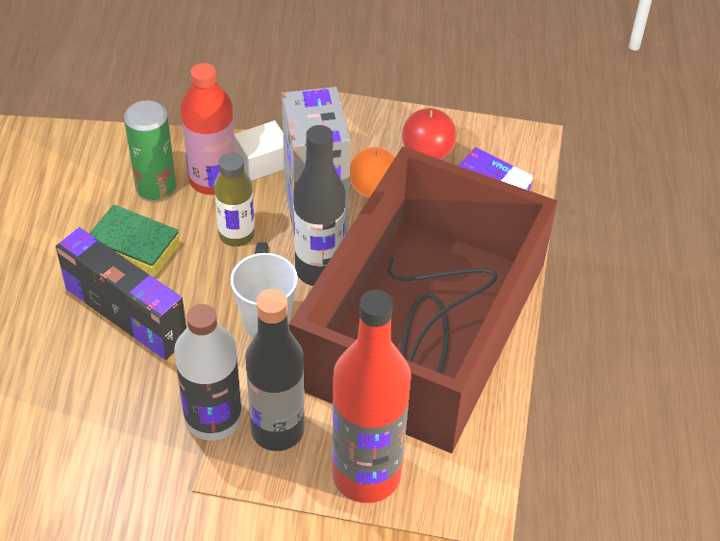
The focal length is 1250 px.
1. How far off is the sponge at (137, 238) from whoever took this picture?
1.54 meters
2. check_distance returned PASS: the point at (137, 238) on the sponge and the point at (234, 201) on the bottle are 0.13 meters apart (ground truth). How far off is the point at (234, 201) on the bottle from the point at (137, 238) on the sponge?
0.13 meters
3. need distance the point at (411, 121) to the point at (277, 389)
0.48 meters
